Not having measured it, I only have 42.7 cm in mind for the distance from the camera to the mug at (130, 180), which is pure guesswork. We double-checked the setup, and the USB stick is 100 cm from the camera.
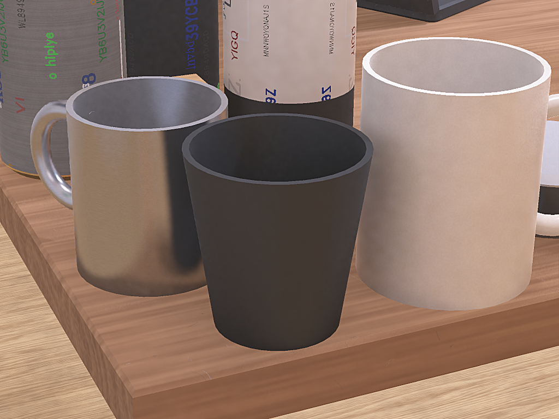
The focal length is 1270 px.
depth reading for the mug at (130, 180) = 56 cm.
